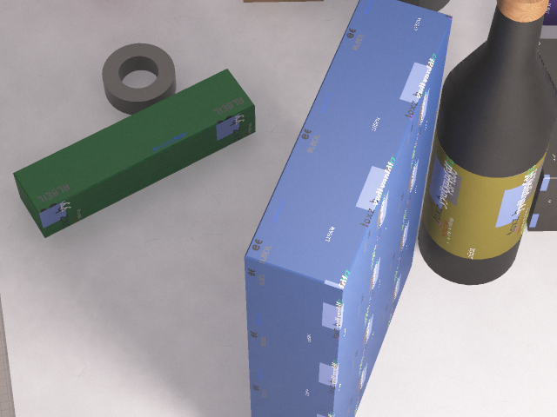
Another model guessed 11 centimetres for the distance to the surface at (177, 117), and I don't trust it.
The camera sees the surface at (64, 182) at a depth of 107 centimetres.
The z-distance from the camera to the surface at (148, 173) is 110 centimetres.
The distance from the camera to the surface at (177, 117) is 110 centimetres.
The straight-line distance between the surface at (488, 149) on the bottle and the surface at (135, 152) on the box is 30 centimetres.
